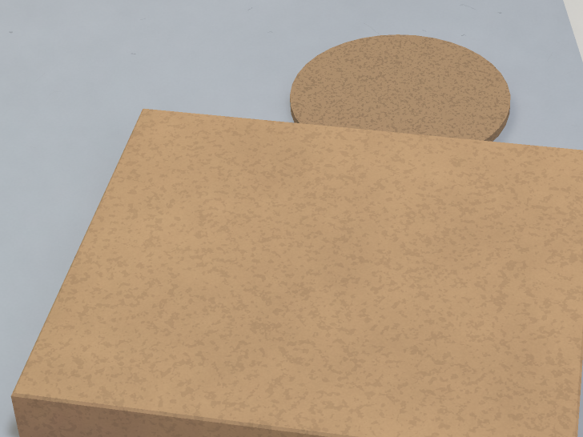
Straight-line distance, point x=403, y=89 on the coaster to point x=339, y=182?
8.8 centimeters.
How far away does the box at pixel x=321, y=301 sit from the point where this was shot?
49 centimeters.
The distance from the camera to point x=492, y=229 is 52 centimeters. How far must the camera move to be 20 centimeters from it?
32 centimeters.
